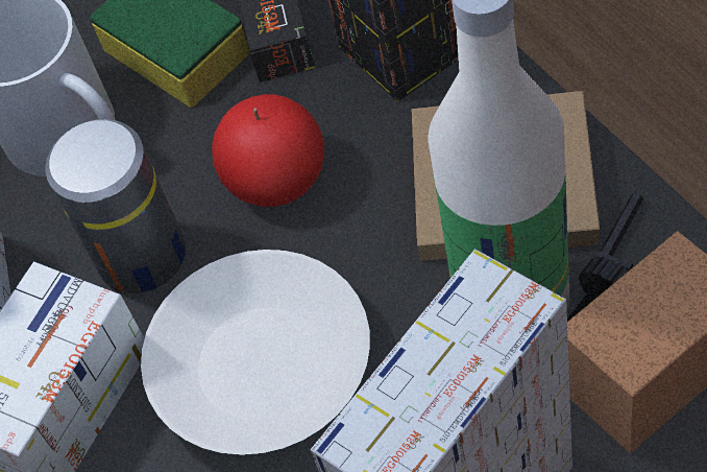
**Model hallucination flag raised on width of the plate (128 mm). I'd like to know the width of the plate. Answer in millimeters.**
About 153 mm across.

